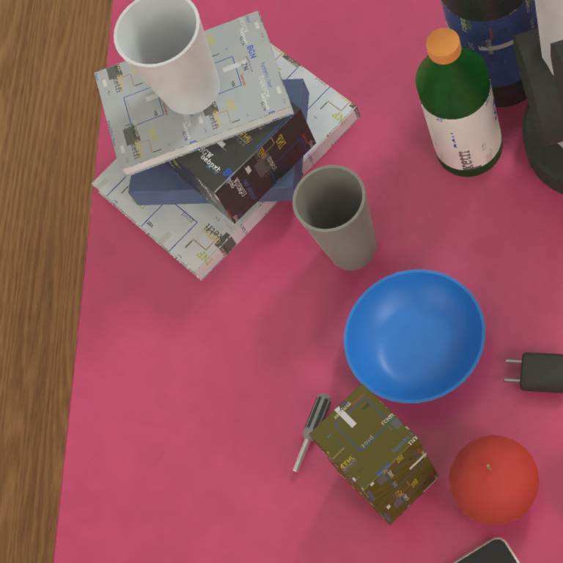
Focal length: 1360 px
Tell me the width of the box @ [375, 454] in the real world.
approx. 2.6 inches

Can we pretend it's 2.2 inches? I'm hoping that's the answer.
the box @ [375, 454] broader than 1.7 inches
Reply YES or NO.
YES

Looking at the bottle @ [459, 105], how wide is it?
approx. 2.6 inches

